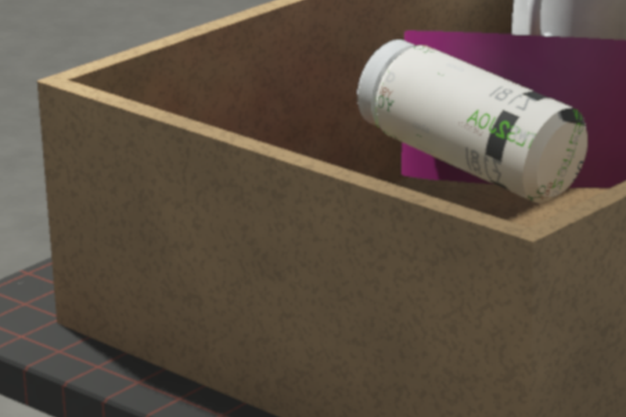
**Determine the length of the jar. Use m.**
~0.15 metres

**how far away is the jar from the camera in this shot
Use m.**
~1.37 metres

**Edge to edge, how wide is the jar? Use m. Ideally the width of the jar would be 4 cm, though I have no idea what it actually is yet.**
~0.06 metres

